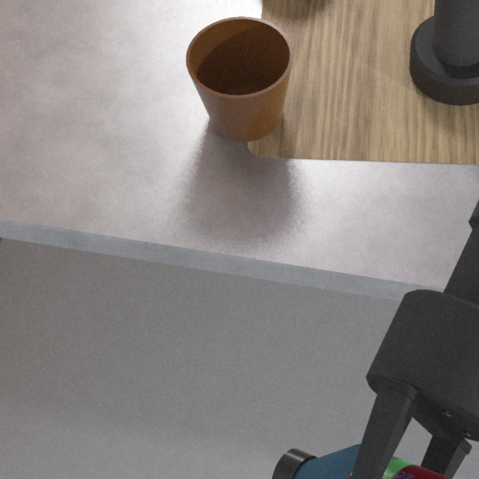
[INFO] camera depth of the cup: 43 inches
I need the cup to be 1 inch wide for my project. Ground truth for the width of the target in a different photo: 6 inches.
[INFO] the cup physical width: 3 inches
